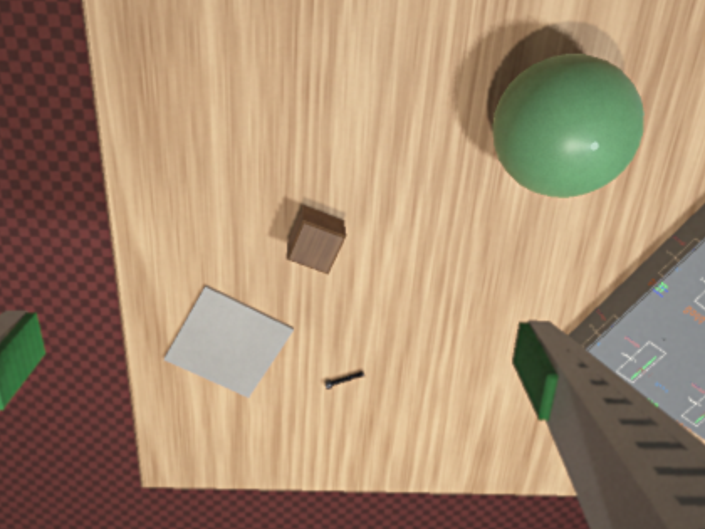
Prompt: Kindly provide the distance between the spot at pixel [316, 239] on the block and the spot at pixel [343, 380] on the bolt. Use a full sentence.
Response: The straight-line distance between the spot at pixel [316, 239] on the block and the spot at pixel [343, 380] on the bolt is 0.111 m.

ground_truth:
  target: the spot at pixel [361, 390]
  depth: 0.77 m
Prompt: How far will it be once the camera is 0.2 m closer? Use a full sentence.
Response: It works out to 0.57 m.

